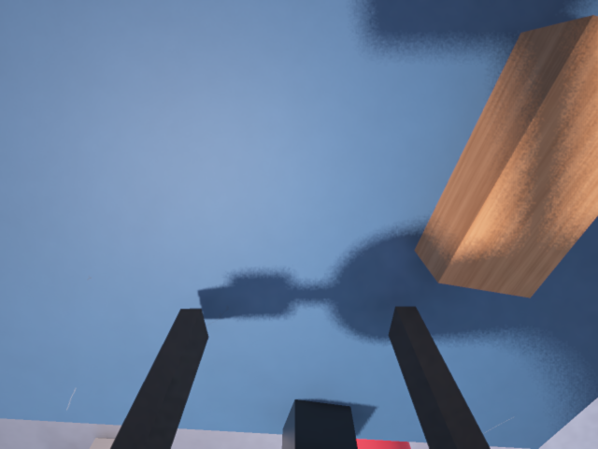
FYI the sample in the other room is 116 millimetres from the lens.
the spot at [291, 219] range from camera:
118 millimetres.
